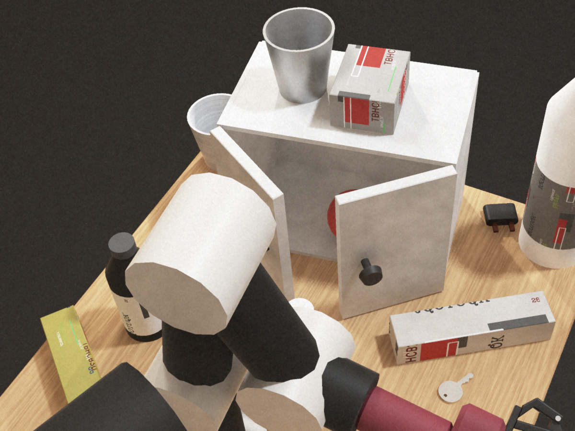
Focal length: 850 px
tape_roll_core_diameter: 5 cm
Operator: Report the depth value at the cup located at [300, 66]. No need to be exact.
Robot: 96 cm
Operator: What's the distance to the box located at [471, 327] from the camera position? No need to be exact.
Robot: 101 cm
